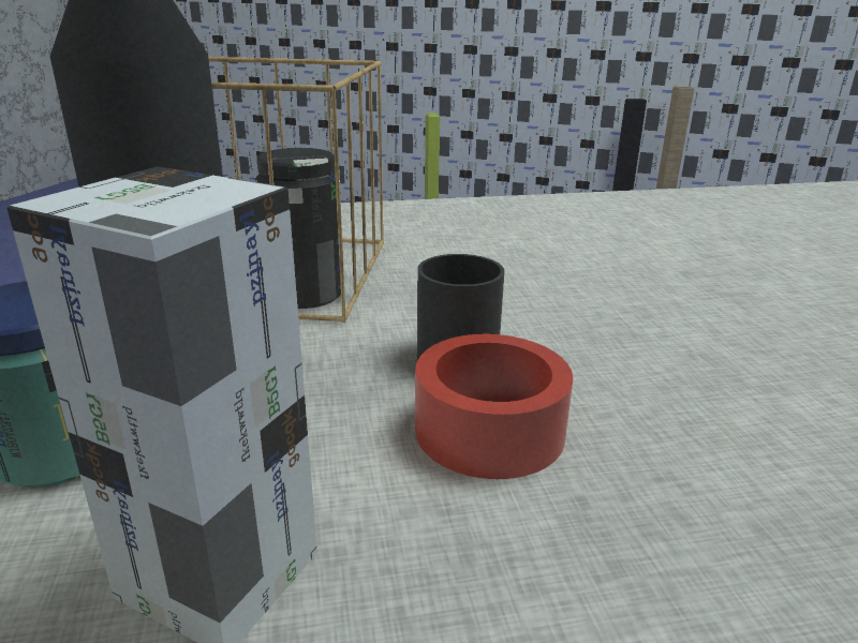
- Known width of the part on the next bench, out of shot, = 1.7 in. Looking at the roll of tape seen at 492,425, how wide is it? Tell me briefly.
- My estimate is 3.8 in.
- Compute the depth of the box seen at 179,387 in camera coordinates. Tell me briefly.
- Looks like 9.3 in.
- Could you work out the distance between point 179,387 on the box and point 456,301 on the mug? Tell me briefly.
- Around 11 in, point to point.
